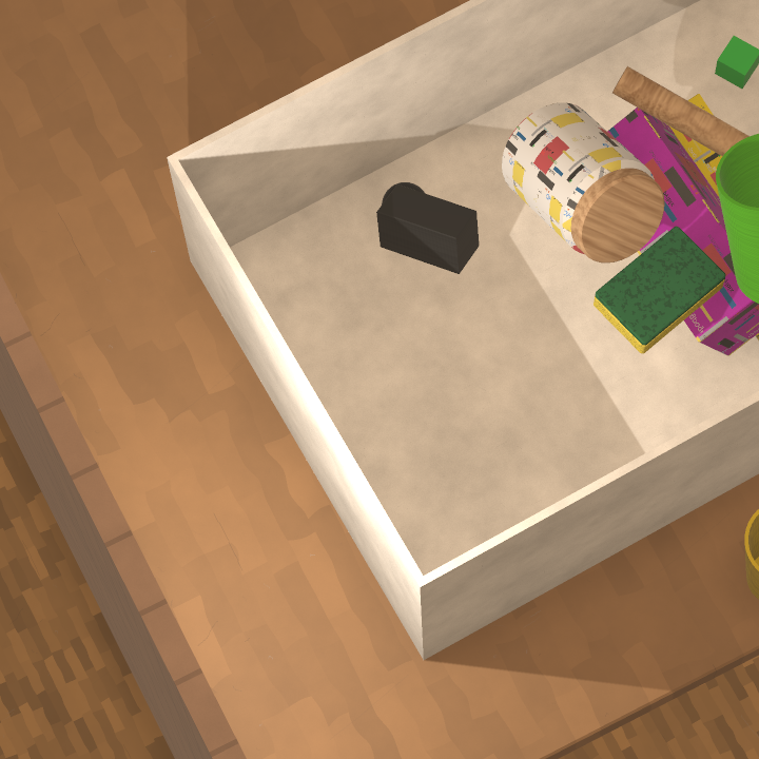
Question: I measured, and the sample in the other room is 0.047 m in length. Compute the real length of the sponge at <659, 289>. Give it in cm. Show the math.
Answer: Depth ~ 240.6 cm
Edges: (614, 326), (703, 252)
Size in pixels = sqrt((703 - 614)**2 + (326 - 252)**2) = 116 px
Focal length ~ 3070 px
Physical size = depth * size in pixels / focal length = 240.6 * 116 / 3070 = 9.1 cm
